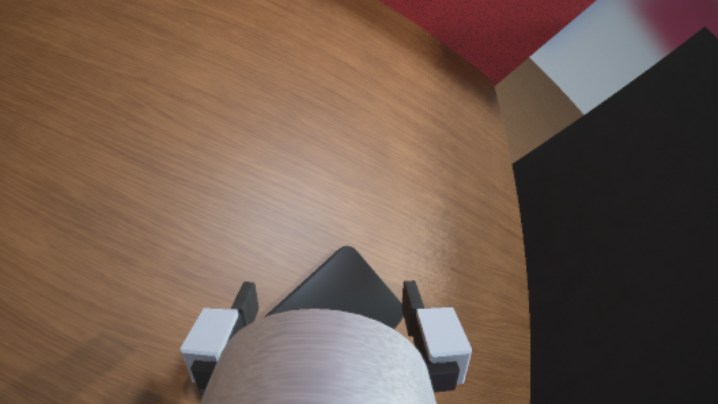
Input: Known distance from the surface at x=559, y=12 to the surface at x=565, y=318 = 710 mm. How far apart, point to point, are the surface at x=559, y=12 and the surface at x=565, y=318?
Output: 710 mm.
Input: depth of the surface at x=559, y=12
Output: 627 mm.
